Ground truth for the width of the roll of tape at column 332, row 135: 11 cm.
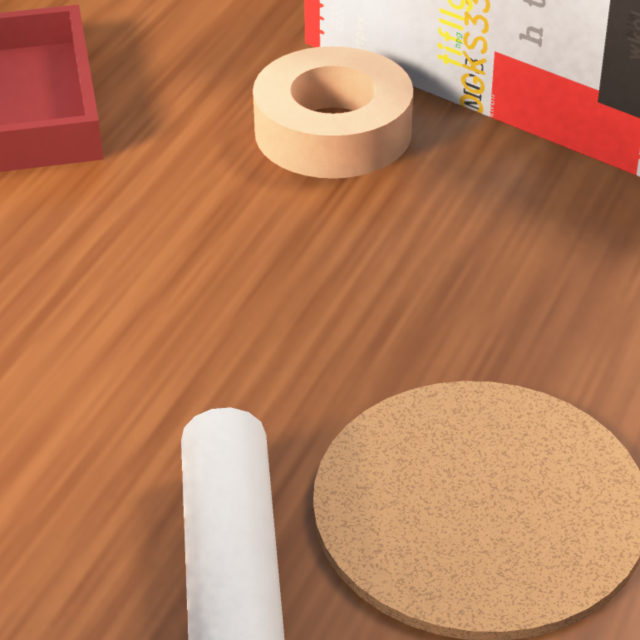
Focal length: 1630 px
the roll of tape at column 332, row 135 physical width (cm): 11
